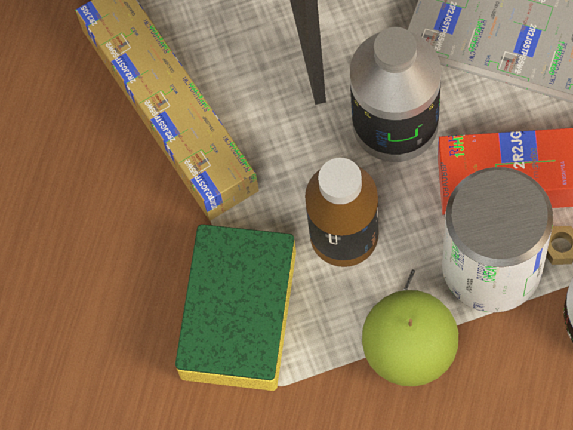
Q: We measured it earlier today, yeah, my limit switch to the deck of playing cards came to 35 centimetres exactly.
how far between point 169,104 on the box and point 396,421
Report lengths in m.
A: ~0.29 meters
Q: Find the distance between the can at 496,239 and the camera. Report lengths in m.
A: ~1.28 meters
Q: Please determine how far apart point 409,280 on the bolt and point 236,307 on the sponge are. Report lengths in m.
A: ~0.13 meters
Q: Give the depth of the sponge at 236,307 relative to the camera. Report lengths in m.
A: ~1.35 meters
